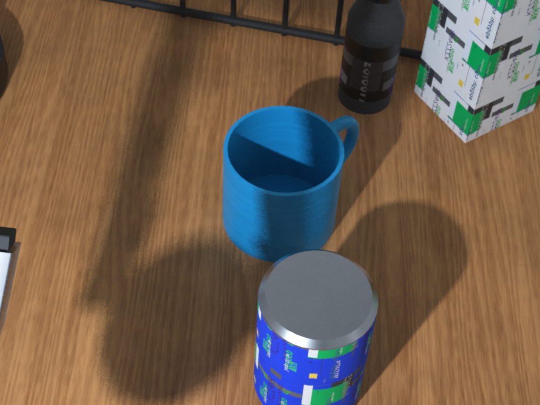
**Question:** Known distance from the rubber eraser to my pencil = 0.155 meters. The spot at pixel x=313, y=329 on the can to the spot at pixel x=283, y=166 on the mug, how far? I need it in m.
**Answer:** 0.233 meters

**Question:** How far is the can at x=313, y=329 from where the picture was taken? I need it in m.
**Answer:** 0.612 meters

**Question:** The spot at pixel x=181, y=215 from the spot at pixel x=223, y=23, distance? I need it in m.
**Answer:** 0.228 meters

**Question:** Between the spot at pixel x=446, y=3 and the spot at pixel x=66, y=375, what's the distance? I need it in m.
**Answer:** 0.405 meters

